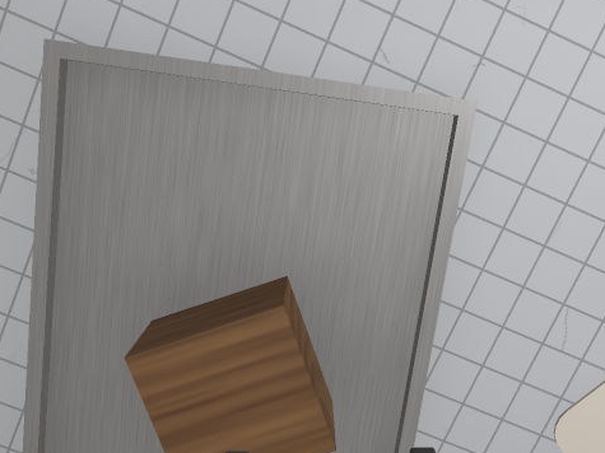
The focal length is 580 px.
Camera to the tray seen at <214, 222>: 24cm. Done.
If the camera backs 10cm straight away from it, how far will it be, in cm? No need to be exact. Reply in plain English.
Going by the figure you gave, it's 34cm.

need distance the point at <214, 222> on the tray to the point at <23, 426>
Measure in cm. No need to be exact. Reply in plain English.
I get 13cm.

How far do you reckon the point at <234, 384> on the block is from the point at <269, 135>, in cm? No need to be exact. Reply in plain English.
It comes to 10cm.

